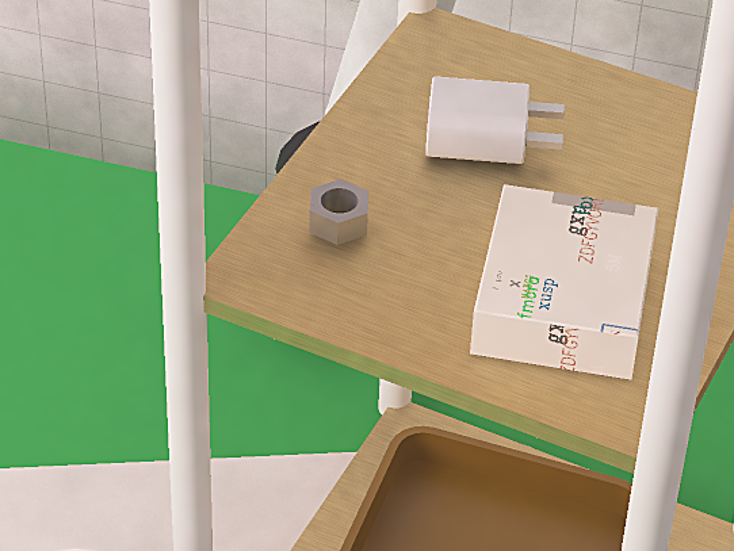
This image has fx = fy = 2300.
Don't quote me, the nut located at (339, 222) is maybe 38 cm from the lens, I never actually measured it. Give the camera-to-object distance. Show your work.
True size ≈ 2.6 cm
Edge pixels: (310, 210), (368, 213)
Size in the image = √((368 − 310)² + (213 − 210)²) = 58 px
Distance from the camera = focal length × true size / size in the image = 2300 × 2.6 / 58 = 103.1 cm
